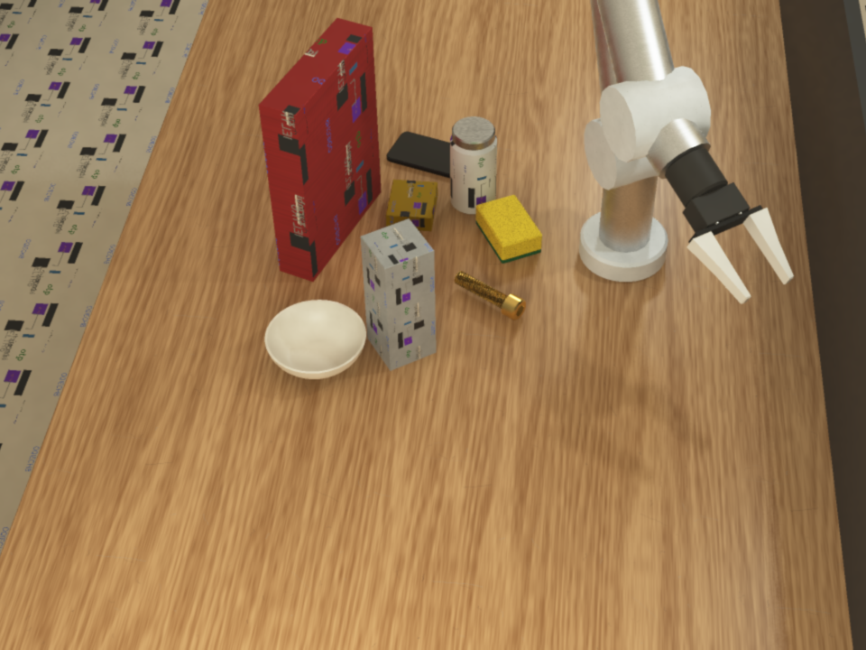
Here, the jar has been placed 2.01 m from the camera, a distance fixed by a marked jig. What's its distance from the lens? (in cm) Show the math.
Depth ≈ 201.0 cm (given)
There's nothing to calculate: the depth is 201.0 cm.
